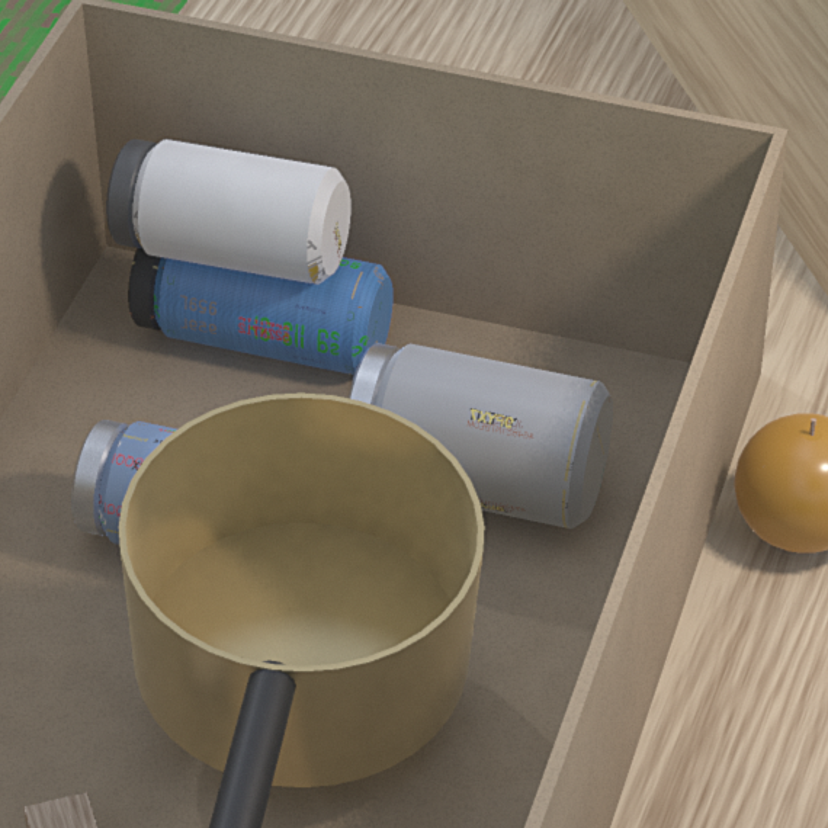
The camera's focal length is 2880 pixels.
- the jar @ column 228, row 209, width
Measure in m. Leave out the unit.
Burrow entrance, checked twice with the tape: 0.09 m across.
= 0.06
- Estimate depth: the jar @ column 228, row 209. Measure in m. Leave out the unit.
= 1.54
